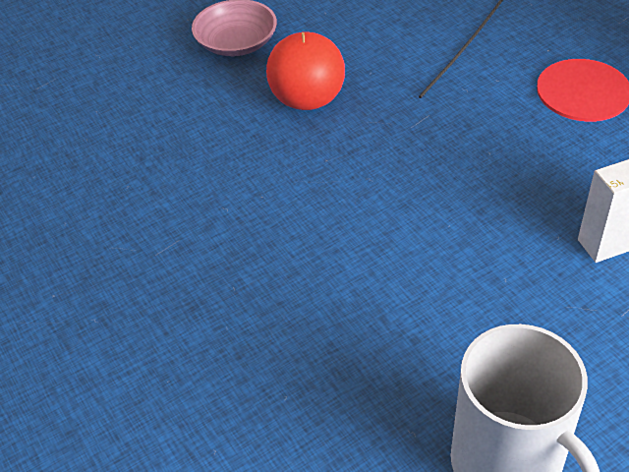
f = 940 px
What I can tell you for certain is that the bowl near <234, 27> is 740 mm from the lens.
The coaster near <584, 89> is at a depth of 670 mm.
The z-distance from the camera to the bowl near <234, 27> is 740 mm.
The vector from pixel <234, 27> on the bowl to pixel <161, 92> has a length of 89 mm.
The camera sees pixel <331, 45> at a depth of 650 mm.
